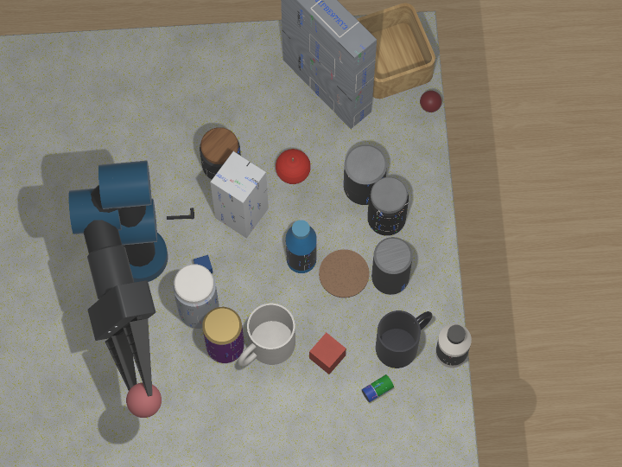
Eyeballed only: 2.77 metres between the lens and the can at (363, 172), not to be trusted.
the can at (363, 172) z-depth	3.24 metres.
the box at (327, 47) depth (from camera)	3.17 metres.
